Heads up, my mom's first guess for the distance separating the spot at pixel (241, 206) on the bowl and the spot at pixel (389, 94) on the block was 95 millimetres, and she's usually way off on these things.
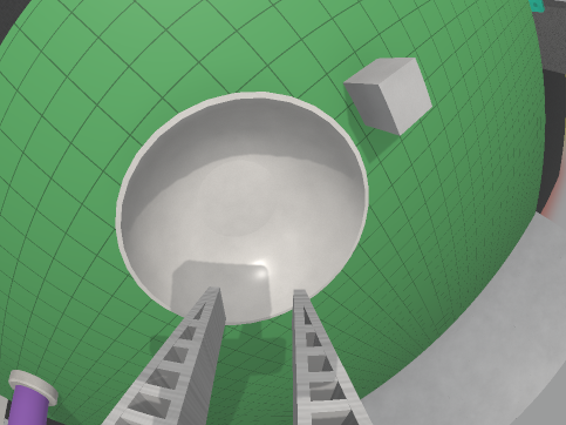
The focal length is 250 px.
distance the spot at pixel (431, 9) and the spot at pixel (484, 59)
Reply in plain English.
The direct distance between the spot at pixel (431, 9) and the spot at pixel (484, 59) works out to 120 millimetres.
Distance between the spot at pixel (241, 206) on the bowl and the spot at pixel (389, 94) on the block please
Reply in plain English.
The distance from the spot at pixel (241, 206) on the bowl to the spot at pixel (389, 94) on the block is 129 millimetres.
